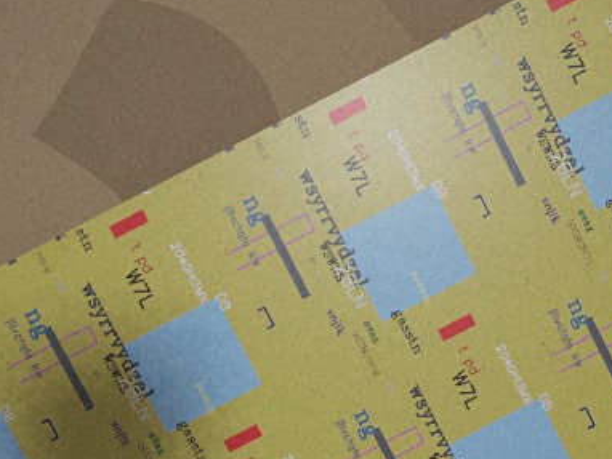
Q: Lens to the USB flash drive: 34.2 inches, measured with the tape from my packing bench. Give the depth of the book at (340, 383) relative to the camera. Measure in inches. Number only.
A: 5.4
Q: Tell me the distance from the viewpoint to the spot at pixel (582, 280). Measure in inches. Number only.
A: 5.6
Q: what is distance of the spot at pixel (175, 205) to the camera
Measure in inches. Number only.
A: 5.4
